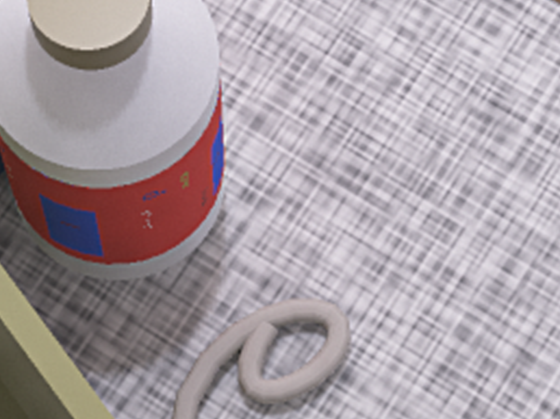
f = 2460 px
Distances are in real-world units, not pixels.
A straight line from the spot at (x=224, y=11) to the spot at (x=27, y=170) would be 4.6 inches long.
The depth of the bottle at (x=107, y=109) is 24.1 inches.
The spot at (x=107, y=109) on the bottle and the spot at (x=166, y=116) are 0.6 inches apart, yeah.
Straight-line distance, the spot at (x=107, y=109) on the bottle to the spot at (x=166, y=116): 0.6 inches.
